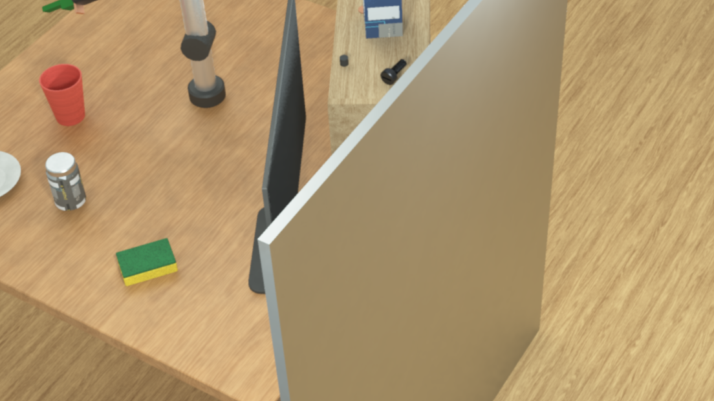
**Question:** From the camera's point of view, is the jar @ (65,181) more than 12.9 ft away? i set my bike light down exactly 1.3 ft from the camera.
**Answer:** No

